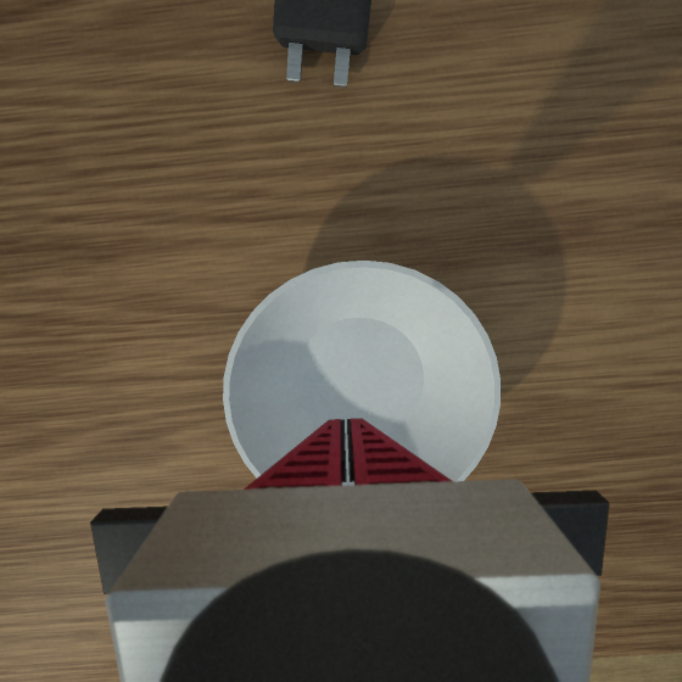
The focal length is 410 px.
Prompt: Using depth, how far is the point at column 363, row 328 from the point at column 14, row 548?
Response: A straight line from the point at column 363, row 328 to the point at column 14, row 548 would be 26.3 cm long.

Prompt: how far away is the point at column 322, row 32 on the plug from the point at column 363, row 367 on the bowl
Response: The straight-line distance between the point at column 363, row 367 on the bowl and the point at column 322, row 32 on the plug is 15.9 cm.

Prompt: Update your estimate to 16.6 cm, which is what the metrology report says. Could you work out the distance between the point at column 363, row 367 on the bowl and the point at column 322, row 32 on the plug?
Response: The point at column 363, row 367 on the bowl and the point at column 322, row 32 on the plug are 16.6 cm apart.

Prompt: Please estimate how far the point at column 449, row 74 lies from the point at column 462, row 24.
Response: The direct distance between the point at column 449, row 74 and the point at column 462, row 24 works out to 2.2 cm.

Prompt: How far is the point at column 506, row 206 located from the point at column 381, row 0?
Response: Straight-line distance, the point at column 506, row 206 to the point at column 381, row 0: 11.8 cm.

